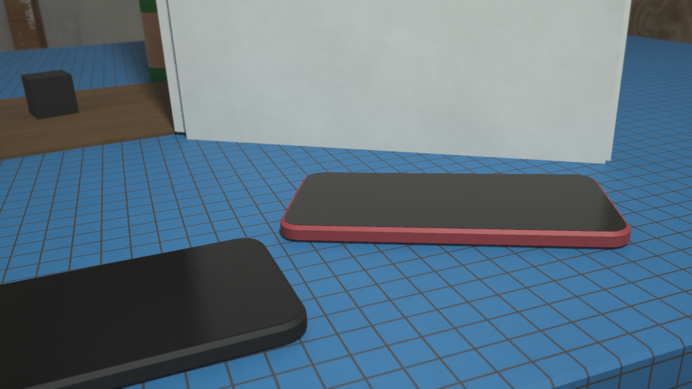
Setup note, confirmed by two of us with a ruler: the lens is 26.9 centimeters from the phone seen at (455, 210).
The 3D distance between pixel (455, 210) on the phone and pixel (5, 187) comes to 25.2 centimeters.
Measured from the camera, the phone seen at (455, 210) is 26.9 centimeters away.
